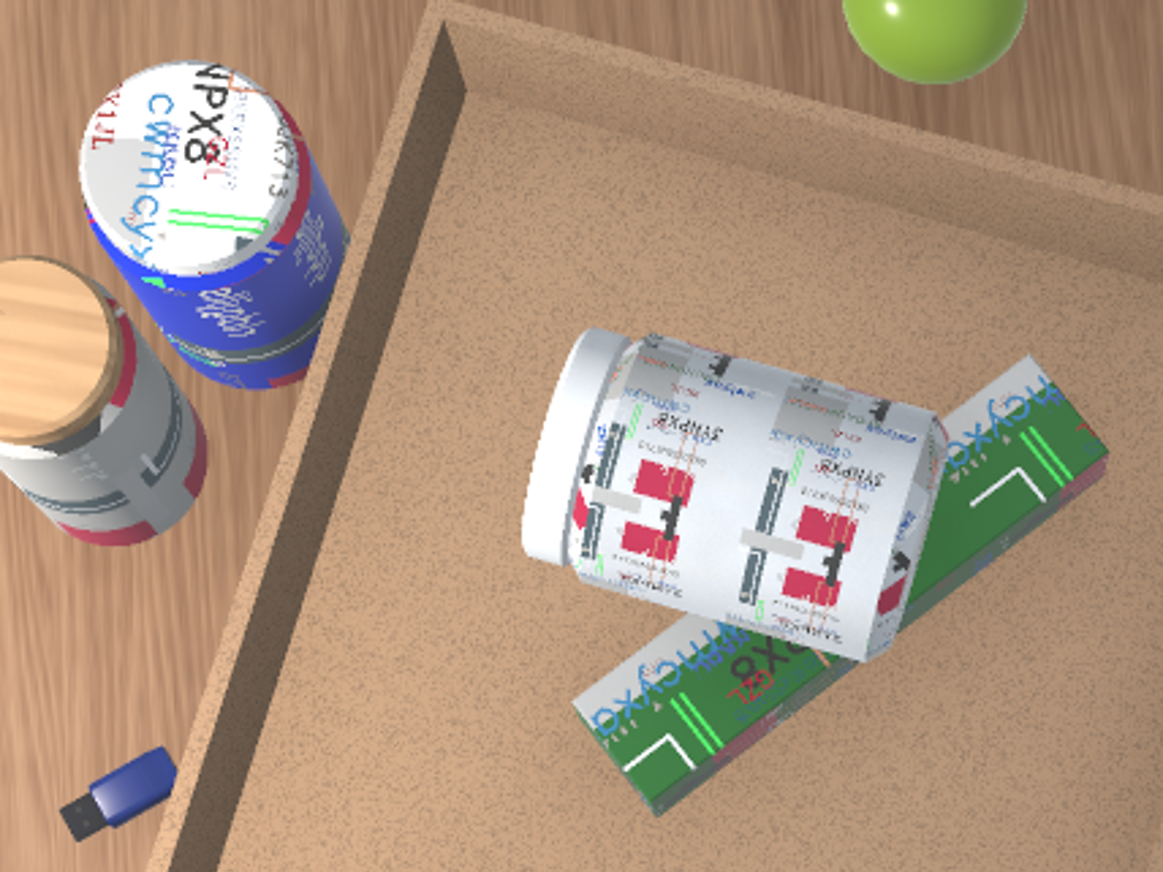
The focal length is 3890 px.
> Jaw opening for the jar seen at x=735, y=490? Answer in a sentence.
Measured across, the jar seen at x=735, y=490 comes to 7.9 centimetres.
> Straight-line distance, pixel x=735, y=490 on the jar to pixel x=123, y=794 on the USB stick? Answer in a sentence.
The direct distance between pixel x=735, y=490 on the jar and pixel x=123, y=794 on the USB stick works out to 24.2 centimetres.
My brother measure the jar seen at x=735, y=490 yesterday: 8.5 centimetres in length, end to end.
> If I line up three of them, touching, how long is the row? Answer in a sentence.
It works out to 25.5 centimetres.
